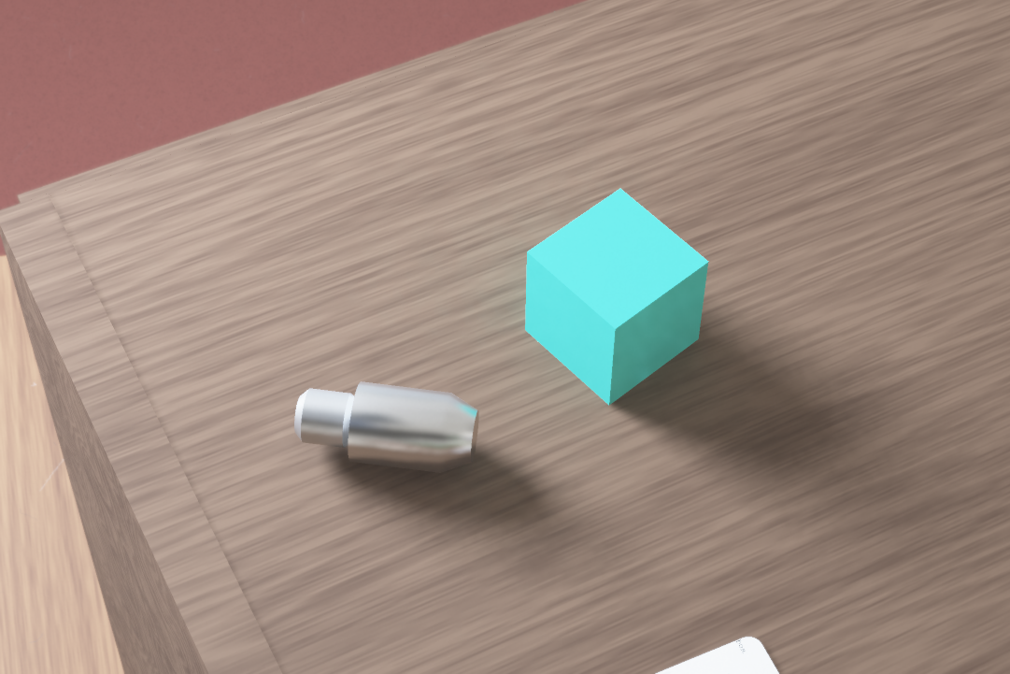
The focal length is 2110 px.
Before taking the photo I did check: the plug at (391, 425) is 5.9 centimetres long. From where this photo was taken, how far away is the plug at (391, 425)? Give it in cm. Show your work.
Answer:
Actual size ≈ 5.9 cm (given)
Edges: (295, 414), (477, 436)
Apparent size = √((477 - 295)² + (436 - 414)²) = 183 px
Depth = focal length × actual size / apparent size = 2110 × 5.9 / 183 = 68.0 cm
